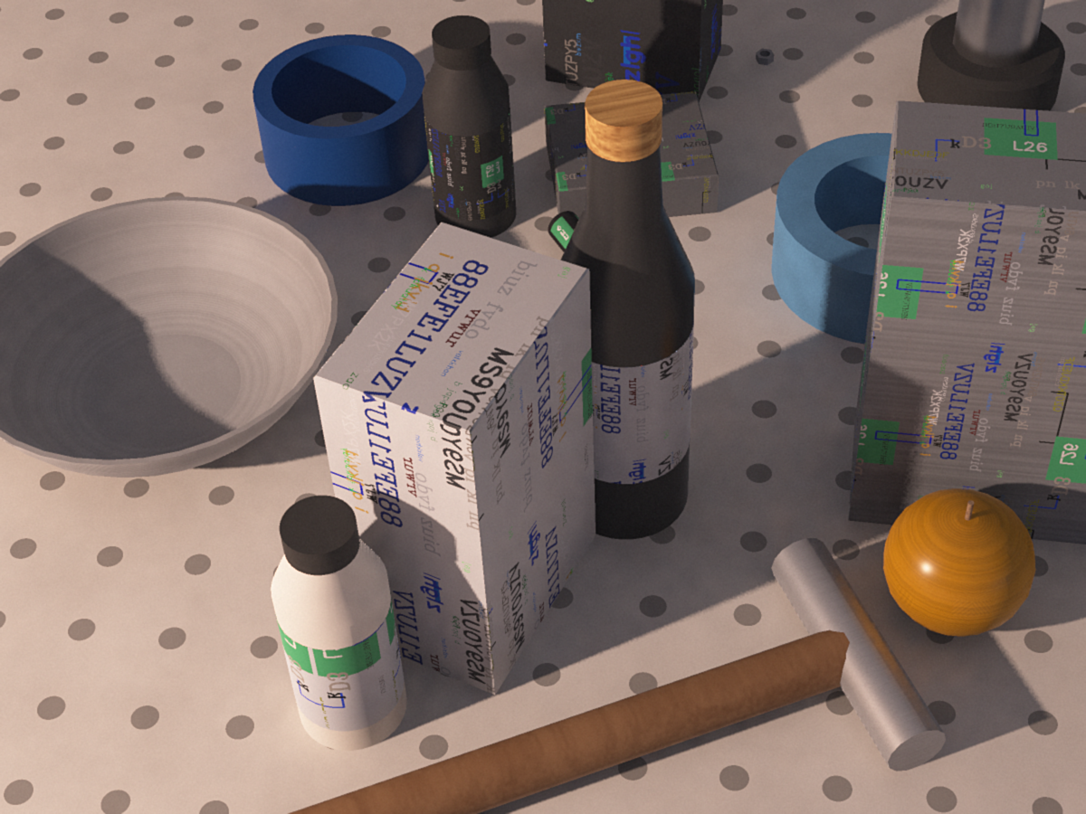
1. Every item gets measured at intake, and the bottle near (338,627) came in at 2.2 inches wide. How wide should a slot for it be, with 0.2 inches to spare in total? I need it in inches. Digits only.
2.4
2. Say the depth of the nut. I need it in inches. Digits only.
53.7
